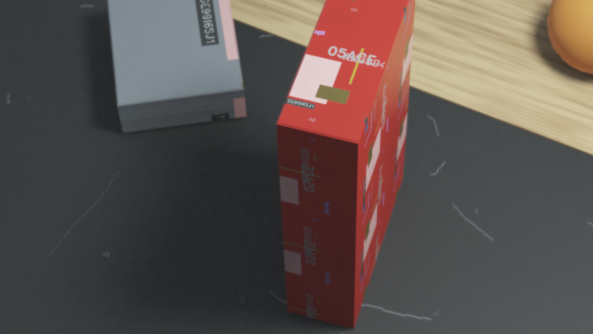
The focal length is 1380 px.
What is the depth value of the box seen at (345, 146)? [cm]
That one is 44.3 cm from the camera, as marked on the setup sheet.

44.3 cm.

